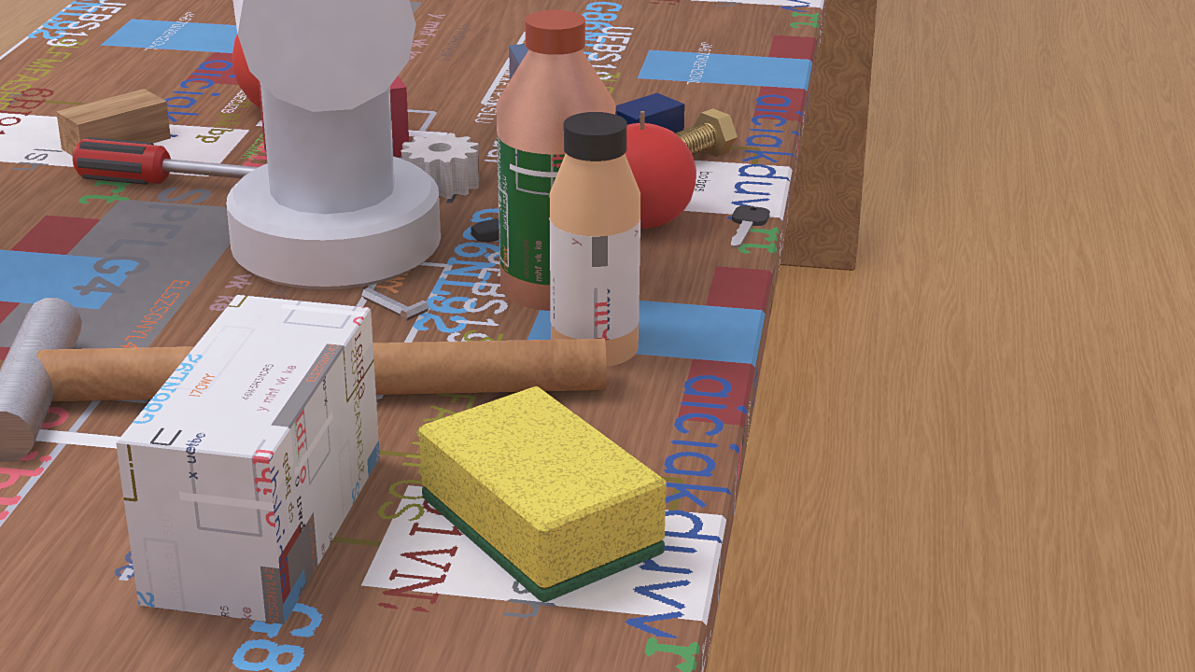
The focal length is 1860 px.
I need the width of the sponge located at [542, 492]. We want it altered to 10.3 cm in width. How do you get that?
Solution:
Distance ≈ 77.5 cm
Opposite edges: (486, 552), (595, 429)
Size in the image = √((595 − 486)² + (552 − 429)²) = 164 px
True size = distance × size in the image ÷ focal length = 77.5 × 164 ÷ 1860 = 6.8 cm
